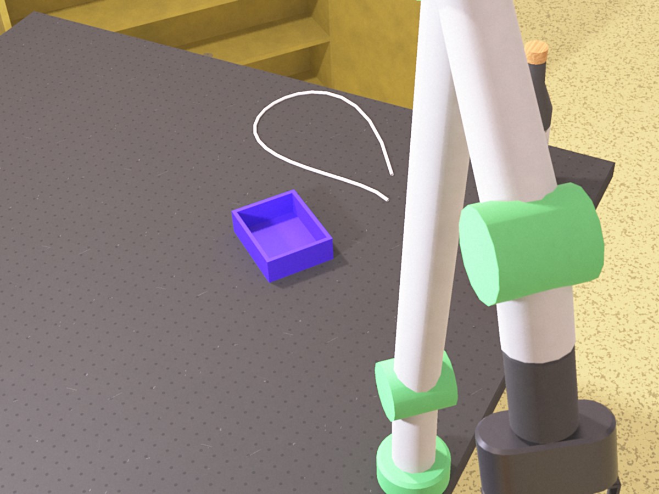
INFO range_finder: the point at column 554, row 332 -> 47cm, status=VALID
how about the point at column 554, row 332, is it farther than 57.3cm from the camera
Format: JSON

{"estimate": false}

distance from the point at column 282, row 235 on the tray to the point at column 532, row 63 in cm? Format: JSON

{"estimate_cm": 30.1}

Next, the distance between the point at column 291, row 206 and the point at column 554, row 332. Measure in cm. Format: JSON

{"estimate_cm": 65.5}

